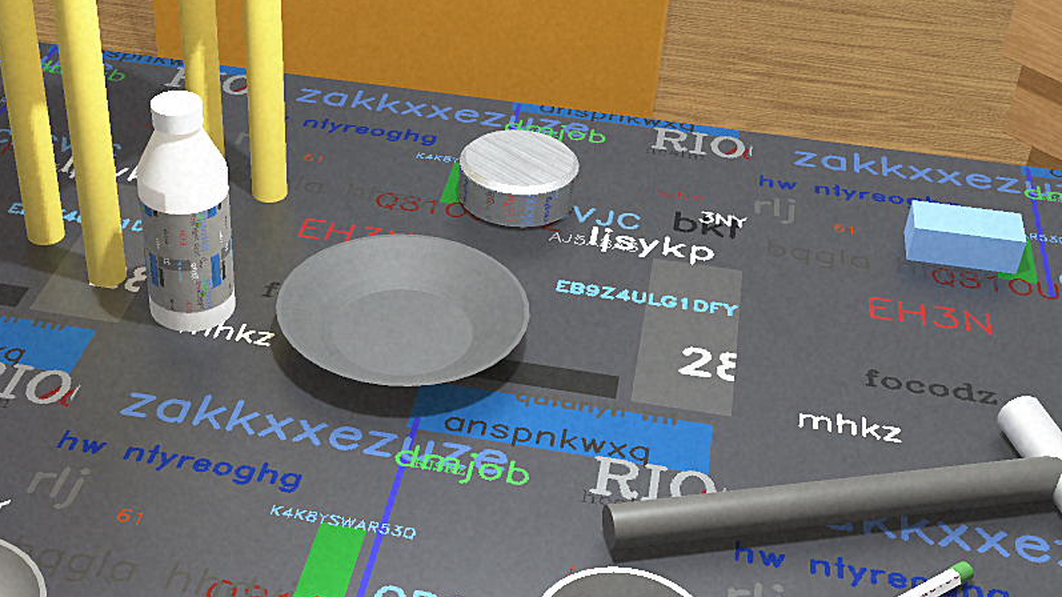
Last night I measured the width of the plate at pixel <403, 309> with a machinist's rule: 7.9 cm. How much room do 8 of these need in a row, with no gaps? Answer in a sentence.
That would be 63.2 cm.

